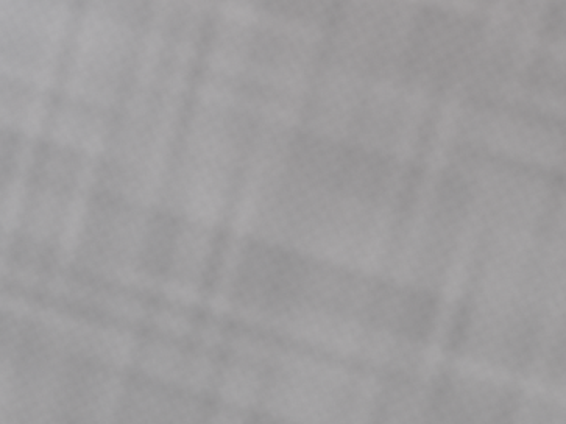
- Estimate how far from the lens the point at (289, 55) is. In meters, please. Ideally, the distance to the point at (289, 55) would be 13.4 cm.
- Roughly 0.186 m
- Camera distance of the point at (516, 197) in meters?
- Roughly 0.182 m
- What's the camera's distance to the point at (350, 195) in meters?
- Roughly 0.187 m
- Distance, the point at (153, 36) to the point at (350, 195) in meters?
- Roughly 0.044 m
